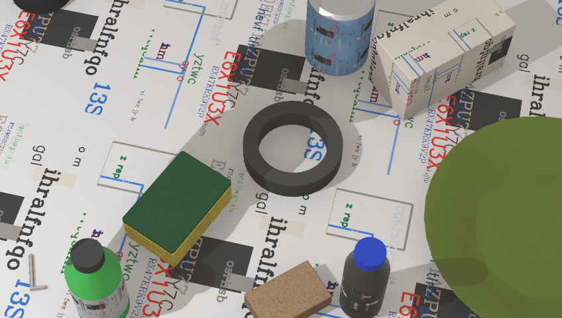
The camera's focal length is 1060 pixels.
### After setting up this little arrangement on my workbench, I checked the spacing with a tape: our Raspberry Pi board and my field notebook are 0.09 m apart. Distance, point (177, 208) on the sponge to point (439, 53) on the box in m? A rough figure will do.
0.33

